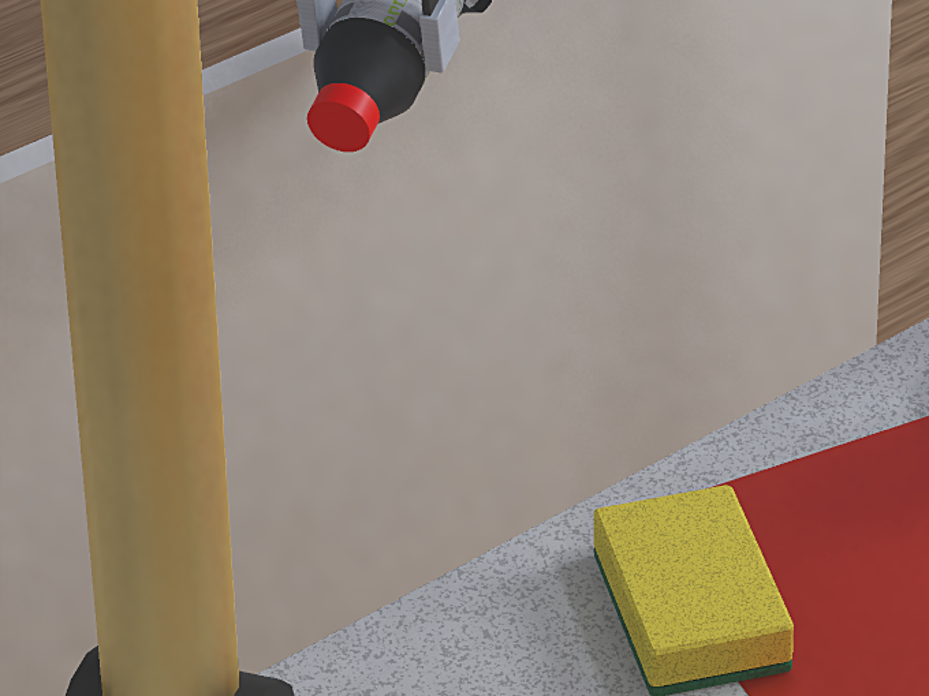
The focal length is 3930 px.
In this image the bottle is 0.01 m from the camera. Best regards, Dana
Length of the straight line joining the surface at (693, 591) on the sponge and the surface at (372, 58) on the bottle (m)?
about 0.31 m

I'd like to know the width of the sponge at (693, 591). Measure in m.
about 0.08 m

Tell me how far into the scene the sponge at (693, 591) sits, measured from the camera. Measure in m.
about 1.9 m

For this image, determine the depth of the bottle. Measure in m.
I think there's been a mix-up: it looks like 1.78 m, not 0.01 m.

